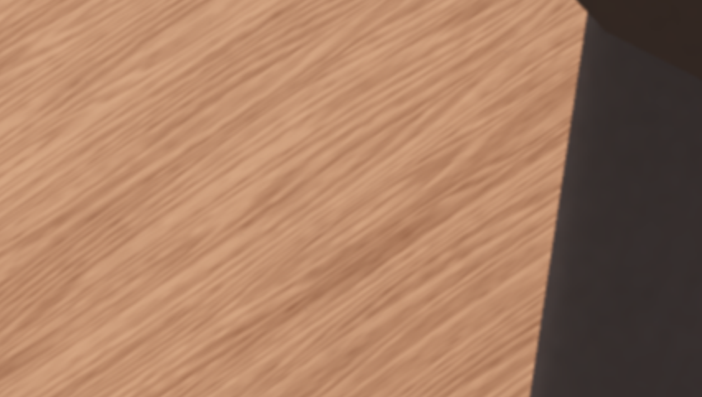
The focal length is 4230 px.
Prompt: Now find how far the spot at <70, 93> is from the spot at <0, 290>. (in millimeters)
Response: Approx. 114 mm.

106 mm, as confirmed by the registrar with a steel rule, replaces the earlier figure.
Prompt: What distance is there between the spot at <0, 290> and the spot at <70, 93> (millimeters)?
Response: 106 mm.

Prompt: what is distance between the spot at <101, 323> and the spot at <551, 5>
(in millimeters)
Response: Approx. 259 mm.

